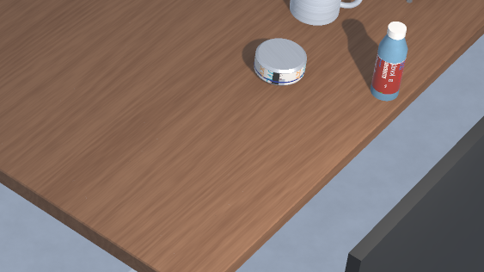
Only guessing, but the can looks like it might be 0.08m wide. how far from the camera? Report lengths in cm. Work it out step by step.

True size ≈ 8.4 cm
Opposite edges: (254, 57), (305, 66)
Size in pixels = √((305 − 254)² + (66 − 57)²) = 52 px
Focal length ≈ 1810 px
Depth = focal length × true size ÷ size in pixels = 1810 × 8.4 ÷ 52 = 292.4 cm
